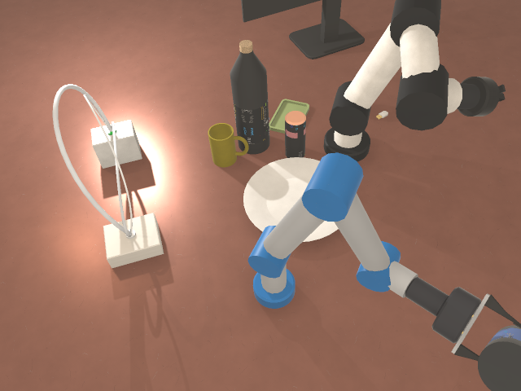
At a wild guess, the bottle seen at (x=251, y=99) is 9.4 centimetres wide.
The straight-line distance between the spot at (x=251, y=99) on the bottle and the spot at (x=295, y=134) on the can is 14.1 centimetres.
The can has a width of 5.1 centimetres.
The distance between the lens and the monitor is 159.7 centimetres.
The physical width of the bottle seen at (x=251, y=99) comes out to 8.3 centimetres.
